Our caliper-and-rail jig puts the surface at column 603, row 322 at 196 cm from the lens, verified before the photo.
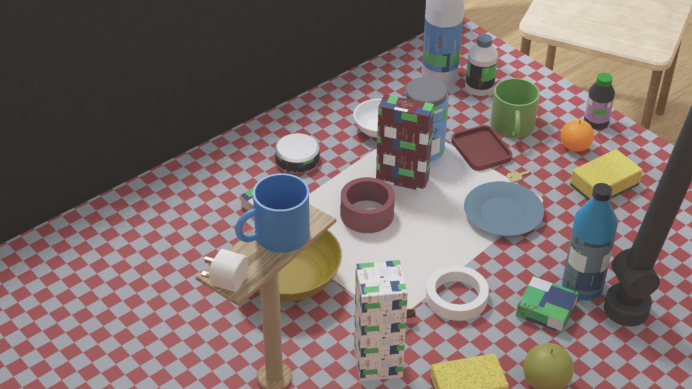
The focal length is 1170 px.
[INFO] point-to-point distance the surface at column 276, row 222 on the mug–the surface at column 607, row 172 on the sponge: 81 cm
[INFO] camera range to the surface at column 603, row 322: 196 cm
